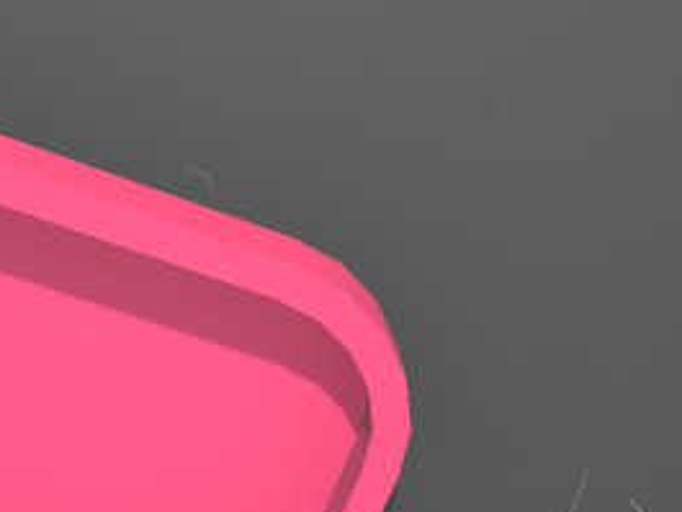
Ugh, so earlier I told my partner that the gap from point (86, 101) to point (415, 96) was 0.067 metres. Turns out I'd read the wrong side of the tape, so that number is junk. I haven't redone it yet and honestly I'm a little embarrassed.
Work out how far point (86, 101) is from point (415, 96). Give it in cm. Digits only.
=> 5.5
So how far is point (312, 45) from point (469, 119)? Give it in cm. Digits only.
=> 2.9
